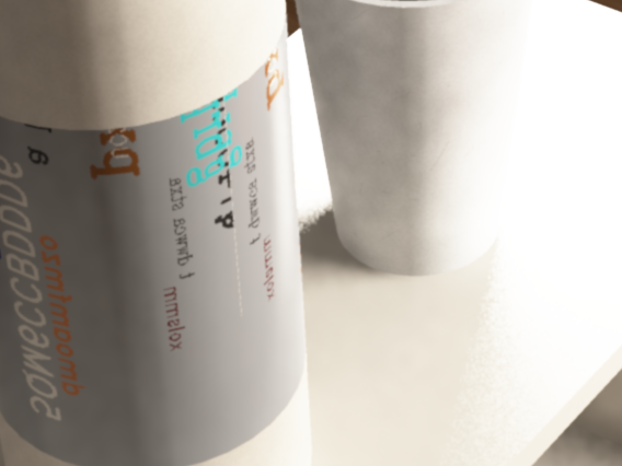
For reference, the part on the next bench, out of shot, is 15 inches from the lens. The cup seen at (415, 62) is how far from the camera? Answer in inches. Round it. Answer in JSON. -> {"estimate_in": 27}
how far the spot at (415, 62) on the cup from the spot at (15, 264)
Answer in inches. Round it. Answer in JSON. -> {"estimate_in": 6}
